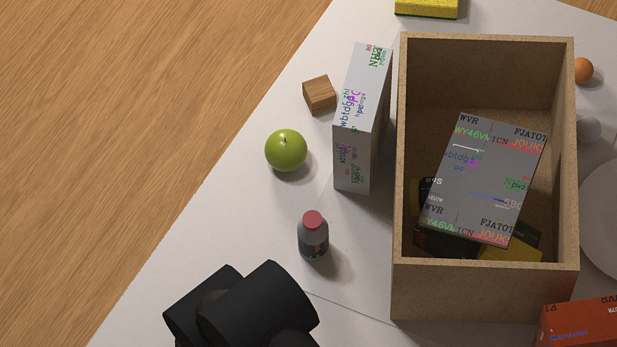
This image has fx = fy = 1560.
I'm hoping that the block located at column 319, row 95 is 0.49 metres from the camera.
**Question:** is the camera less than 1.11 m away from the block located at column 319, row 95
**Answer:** No

